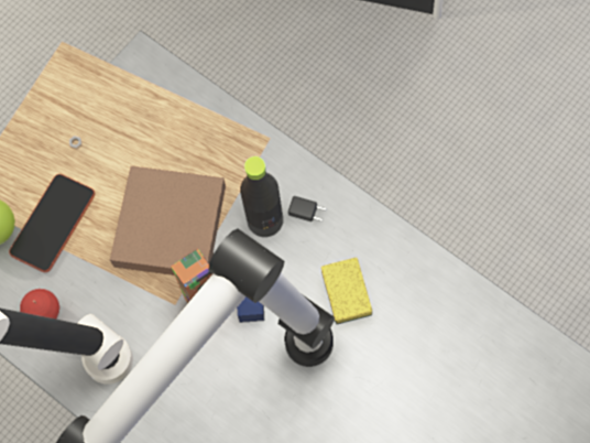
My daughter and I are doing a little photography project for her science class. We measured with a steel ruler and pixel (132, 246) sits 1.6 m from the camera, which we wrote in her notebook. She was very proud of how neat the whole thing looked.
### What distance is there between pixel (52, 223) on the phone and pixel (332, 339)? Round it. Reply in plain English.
The straight-line distance between pixel (52, 223) on the phone and pixel (332, 339) is 0.4 m.

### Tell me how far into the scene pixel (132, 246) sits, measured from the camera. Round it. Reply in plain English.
The camera is separated from pixel (132, 246) by 1.6 m.

